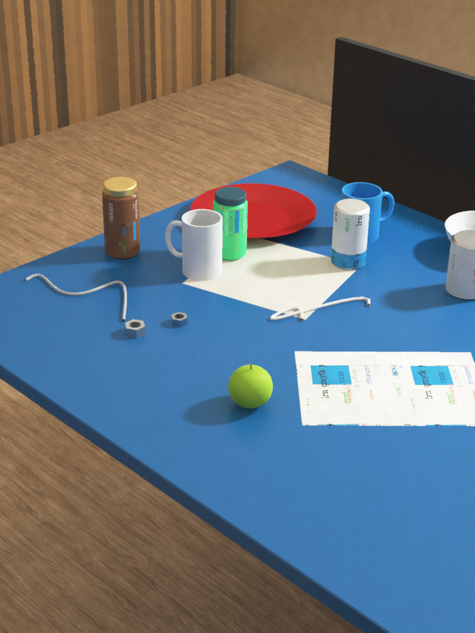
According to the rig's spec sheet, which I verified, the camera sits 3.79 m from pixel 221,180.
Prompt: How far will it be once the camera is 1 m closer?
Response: 2.79 m

